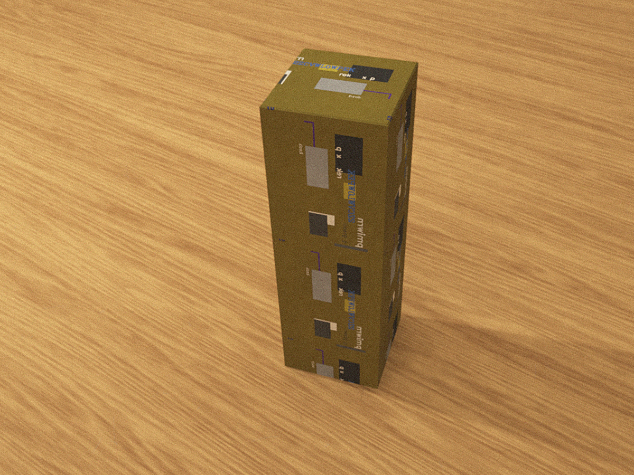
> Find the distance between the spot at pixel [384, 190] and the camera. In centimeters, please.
The distance between the lens and the spot at pixel [384, 190] is 36 centimetres.
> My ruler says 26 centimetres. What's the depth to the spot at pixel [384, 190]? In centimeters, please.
The spot at pixel [384, 190] sits 26 centimetres from the camera.
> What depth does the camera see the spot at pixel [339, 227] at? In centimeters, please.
In camera coordinates, the spot at pixel [339, 227] has a depth of 27.9 centimetres.
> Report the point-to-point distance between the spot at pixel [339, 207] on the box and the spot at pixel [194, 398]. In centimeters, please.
From the spot at pixel [339, 207] on the box to the spot at pixel [194, 398] it is 13.2 centimetres.
